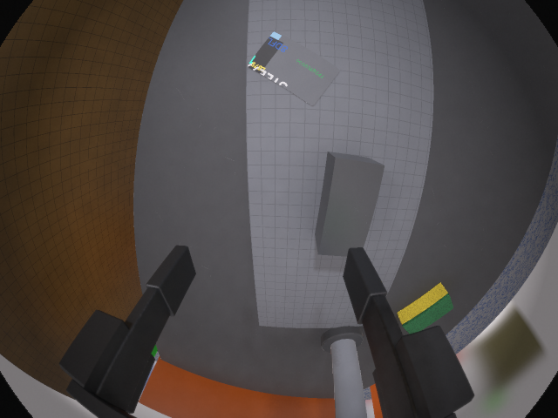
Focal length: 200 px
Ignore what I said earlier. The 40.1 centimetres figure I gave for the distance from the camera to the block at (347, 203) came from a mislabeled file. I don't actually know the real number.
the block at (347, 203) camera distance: 18.7 centimetres
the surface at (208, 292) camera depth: 31.9 centimetres
